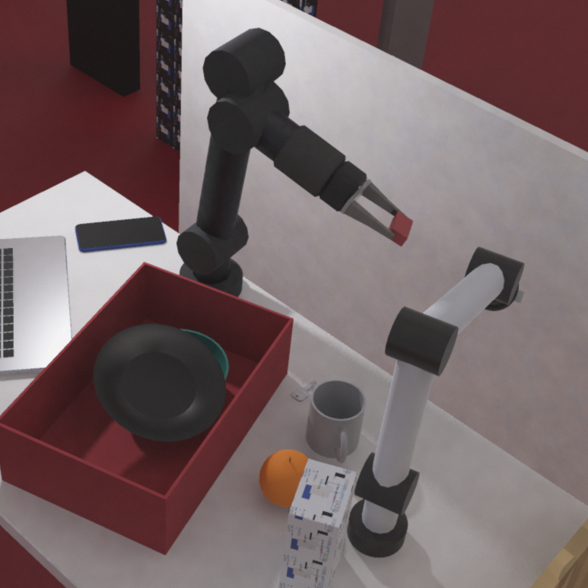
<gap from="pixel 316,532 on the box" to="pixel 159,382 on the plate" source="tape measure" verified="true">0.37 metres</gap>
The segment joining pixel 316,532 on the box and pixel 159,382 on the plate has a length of 0.37 metres.
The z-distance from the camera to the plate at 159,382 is 1.52 metres.
